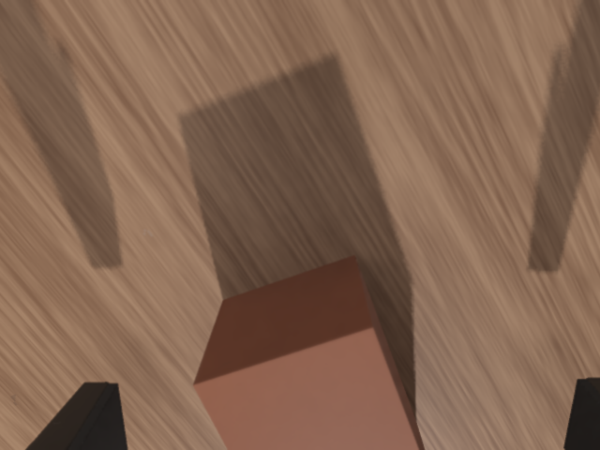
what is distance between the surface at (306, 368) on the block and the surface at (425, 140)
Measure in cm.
6.2
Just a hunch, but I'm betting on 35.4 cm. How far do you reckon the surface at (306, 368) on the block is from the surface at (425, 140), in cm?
6.2
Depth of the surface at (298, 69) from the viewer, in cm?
11.3
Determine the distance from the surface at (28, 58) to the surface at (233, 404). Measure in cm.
9.2
